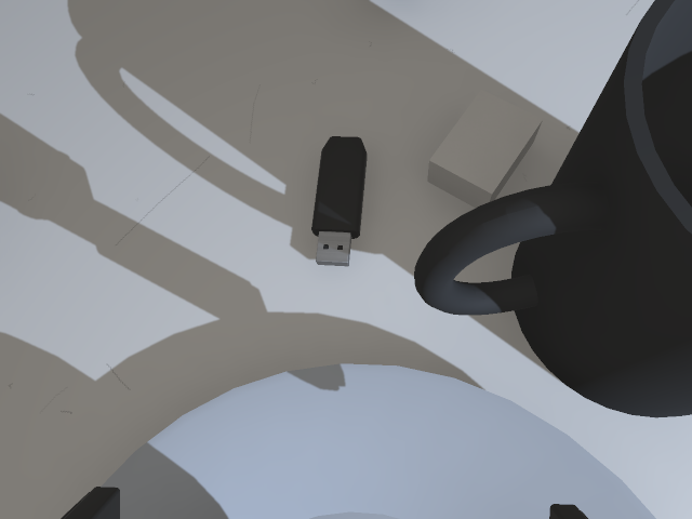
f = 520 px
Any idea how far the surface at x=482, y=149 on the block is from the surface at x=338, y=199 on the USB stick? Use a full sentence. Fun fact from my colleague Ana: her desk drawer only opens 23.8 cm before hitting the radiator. Measured point to point, the surface at x=482, y=149 on the block and the surface at x=338, y=199 on the USB stick are 5.6 cm apart.
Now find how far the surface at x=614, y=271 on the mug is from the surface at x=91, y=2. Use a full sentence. The distance from the surface at x=614, y=271 on the mug to the surface at x=91, y=2 is 27.1 cm.
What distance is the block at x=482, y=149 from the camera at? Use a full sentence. The range from the camera to the block at x=482, y=149 is 18.9 cm.
